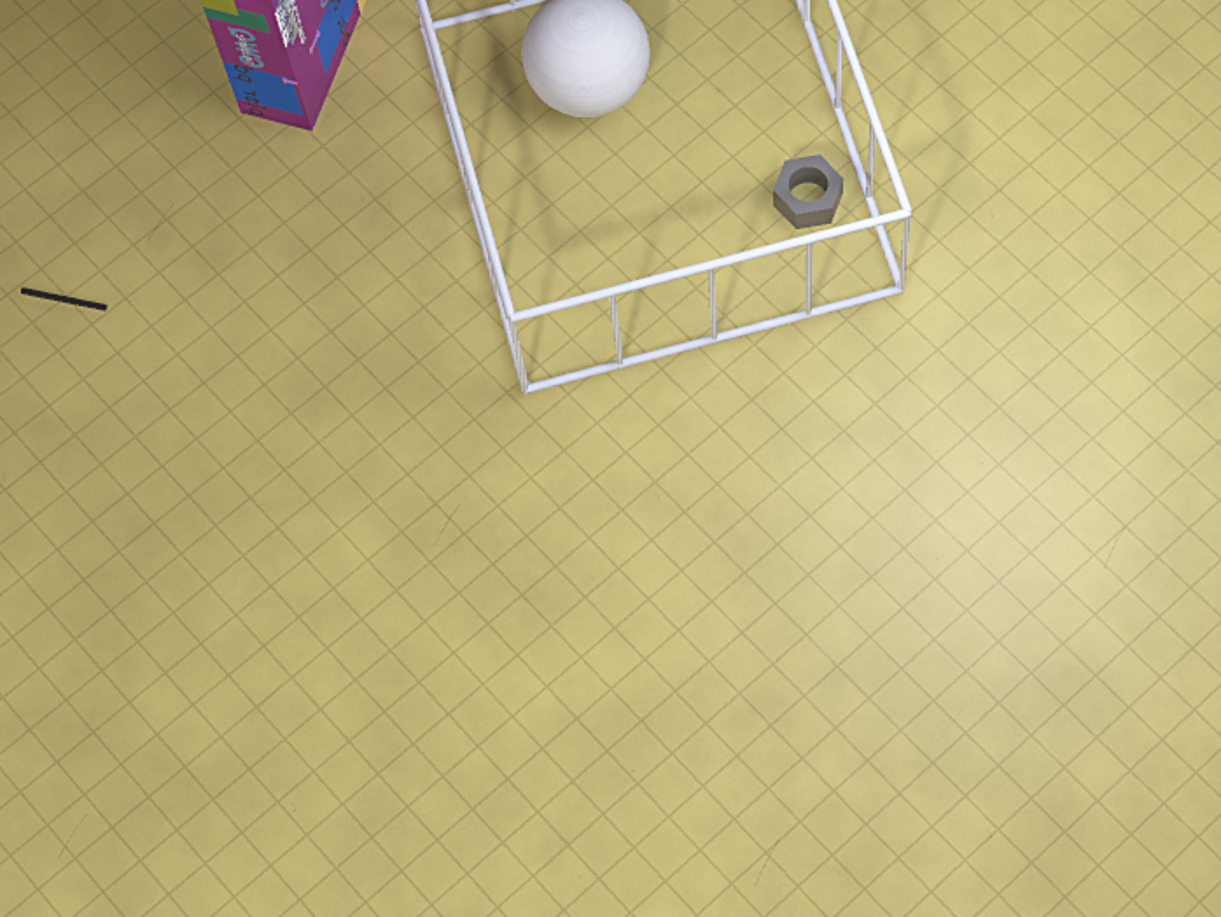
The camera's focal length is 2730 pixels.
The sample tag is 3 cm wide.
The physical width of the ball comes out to 7 cm.
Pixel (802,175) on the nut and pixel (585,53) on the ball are 13 cm apart.
